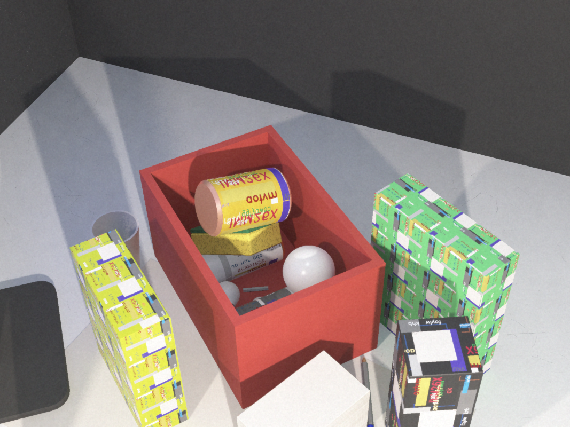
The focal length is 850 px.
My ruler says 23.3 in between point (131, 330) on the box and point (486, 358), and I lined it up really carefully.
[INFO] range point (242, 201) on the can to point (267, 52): 22.7 in
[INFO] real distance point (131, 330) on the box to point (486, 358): 23.3 in
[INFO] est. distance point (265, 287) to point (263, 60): 22.8 in
